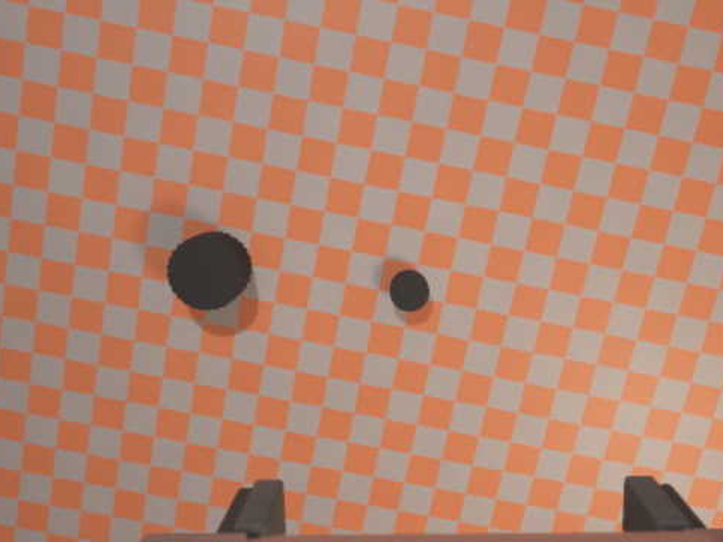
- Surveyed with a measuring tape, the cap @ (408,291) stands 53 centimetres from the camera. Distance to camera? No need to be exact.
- The distance from the camera to the cap @ (408,291) is 53 centimetres.
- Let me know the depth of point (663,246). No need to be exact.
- Point (663,246) is at a depth of 53 centimetres.
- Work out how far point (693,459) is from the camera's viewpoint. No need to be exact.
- The depth of point (693,459) is 56 centimetres.
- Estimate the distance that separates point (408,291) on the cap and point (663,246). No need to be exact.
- Straight-line distance, point (408,291) on the cap to point (663,246): 23 centimetres.
